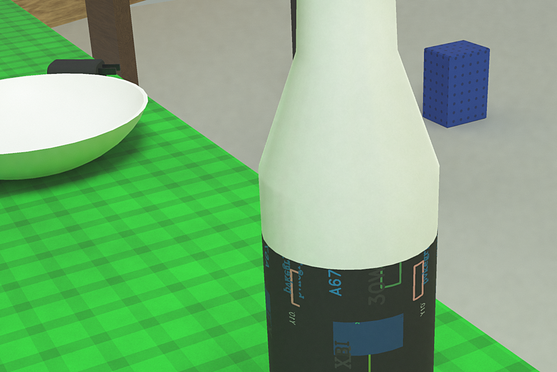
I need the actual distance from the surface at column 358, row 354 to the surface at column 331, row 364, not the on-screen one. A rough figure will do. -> 0.01m
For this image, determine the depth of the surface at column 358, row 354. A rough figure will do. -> 0.3m
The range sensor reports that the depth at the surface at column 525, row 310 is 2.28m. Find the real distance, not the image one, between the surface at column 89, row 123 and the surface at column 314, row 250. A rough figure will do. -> 0.53m
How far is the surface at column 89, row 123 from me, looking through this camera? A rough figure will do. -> 0.8m
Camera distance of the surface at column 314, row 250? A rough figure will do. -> 0.31m
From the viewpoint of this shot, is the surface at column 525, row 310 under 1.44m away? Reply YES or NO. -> NO
